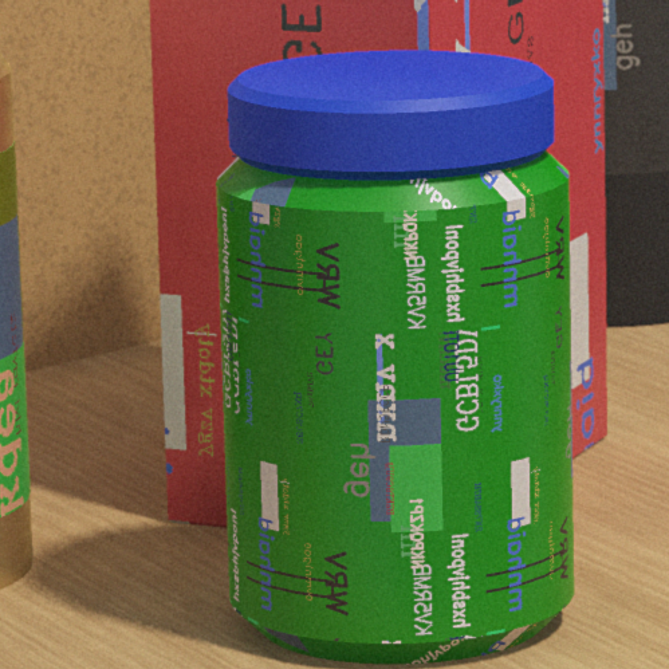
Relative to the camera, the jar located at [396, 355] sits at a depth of 79.6 cm.
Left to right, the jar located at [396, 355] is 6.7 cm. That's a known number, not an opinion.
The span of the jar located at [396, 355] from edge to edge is 6.7 cm.
